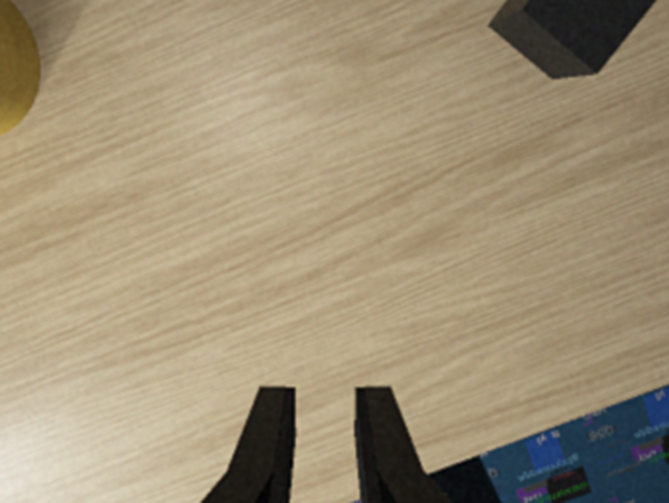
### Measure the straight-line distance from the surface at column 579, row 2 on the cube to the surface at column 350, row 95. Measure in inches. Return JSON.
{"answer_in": 3.7}

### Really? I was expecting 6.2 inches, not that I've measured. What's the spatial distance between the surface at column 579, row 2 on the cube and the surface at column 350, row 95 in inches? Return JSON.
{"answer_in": 3.7}

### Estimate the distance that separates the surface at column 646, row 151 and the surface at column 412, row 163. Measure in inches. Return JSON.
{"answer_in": 4.3}

